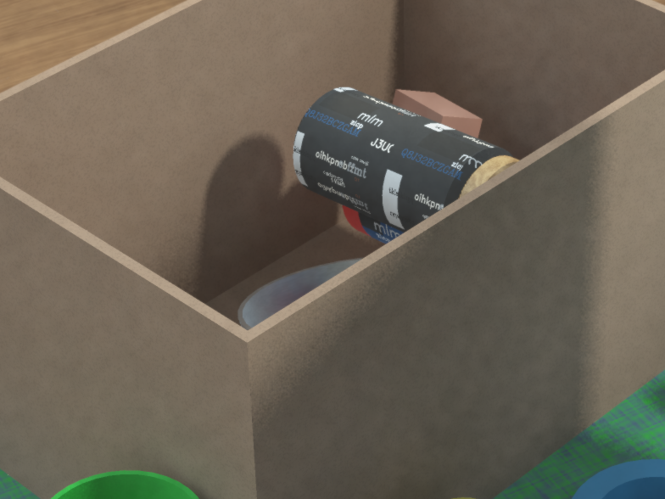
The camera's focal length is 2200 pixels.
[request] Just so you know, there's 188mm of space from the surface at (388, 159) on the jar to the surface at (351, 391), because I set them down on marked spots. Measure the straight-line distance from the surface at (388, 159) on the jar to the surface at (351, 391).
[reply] No need to estimate: it's 188mm.
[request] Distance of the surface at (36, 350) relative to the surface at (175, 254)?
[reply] It comes to 195mm.
